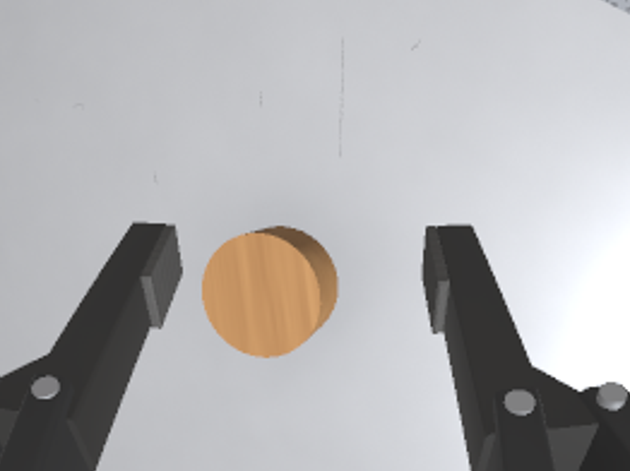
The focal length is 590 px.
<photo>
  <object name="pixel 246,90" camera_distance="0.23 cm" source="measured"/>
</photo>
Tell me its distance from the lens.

Roughly 0.232 meters. The 0.23 cm figure must have the wrong number or unit.

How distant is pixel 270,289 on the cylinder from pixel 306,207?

around 0.038 meters

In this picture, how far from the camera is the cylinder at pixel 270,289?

around 0.211 meters

